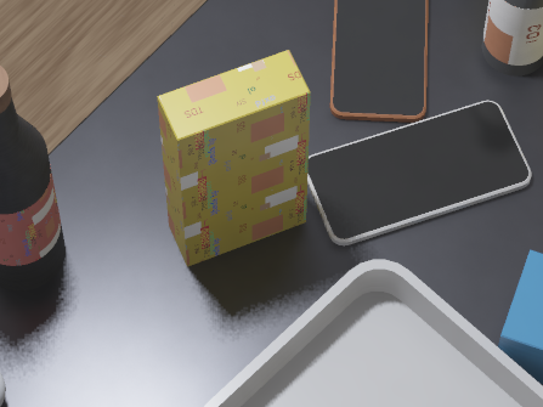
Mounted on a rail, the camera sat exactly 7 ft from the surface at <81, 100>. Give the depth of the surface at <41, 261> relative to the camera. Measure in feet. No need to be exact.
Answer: 4
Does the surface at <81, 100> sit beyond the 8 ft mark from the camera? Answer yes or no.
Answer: no
